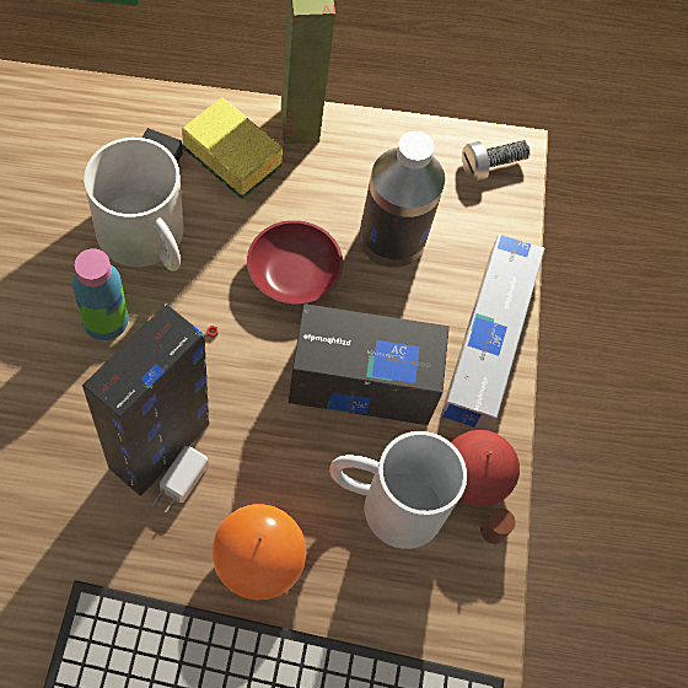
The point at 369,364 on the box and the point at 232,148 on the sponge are 28.1 centimetres apart.
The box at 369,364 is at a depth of 89.7 centimetres.
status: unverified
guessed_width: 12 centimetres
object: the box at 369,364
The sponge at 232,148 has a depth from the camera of 104.4 centimetres.
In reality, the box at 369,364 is 12.7 centimetres wide.
